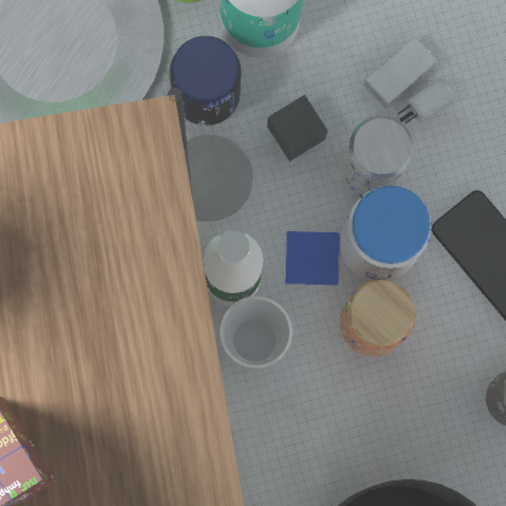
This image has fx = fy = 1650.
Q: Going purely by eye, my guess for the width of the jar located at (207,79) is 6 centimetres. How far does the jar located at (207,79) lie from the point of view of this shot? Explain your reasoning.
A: Physical span ≈ 7.2 cm
Edge pixels: (170, 80), (240, 80)
Span in the image = 240 − 170 = 70 px
Distance = focal length × physical span / span in the image = 1650 × 7.2 / 70 = 169.7 cm
